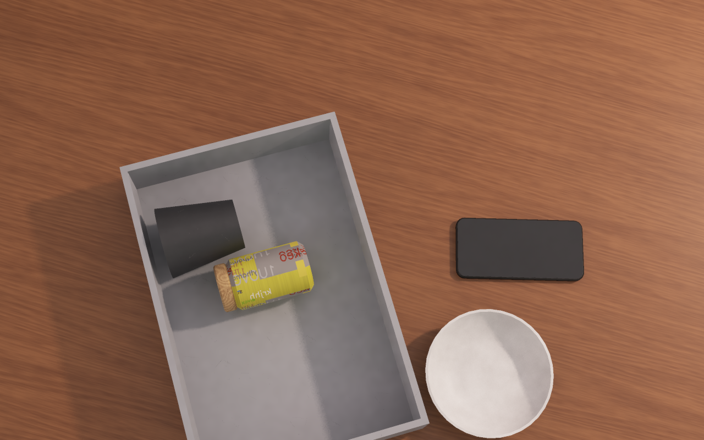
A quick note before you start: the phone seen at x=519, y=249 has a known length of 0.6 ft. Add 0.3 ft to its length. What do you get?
0.9 ft

